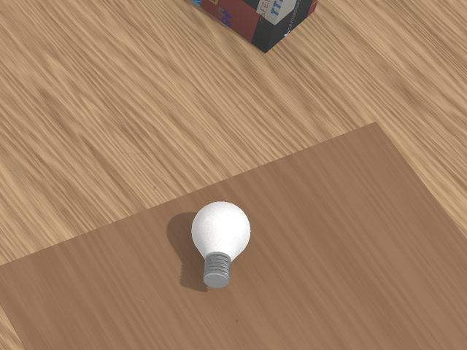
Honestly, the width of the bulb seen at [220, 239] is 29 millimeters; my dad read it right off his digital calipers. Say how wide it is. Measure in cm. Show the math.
Real span ≈ 2.9 cm (your figure)
So the width is 2.9 cm.
